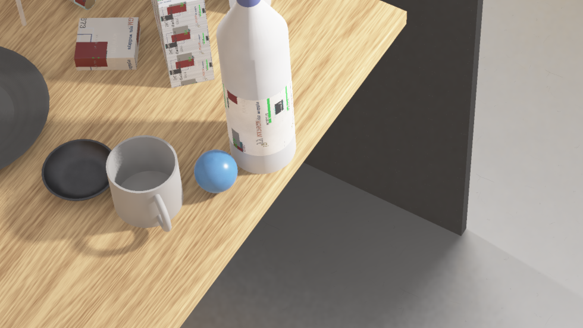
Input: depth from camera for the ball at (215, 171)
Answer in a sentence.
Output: The camera is 6.8ft from the ball at (215, 171).
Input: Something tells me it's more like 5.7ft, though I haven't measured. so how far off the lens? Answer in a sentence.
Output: The ball at (215, 171) sits about 6.8ft away.
